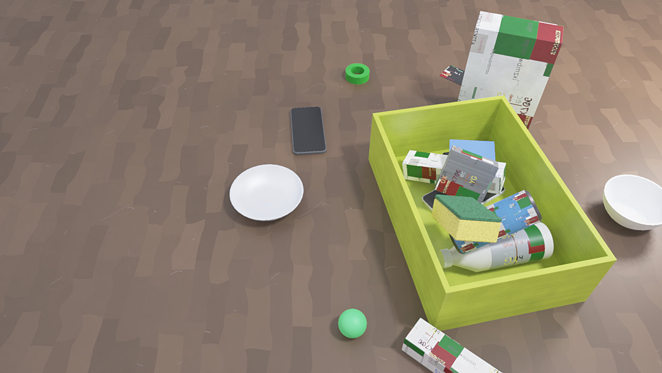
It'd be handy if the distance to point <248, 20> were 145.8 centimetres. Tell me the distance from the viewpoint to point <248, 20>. 138 centimetres
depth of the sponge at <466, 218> 74.3 centimetres
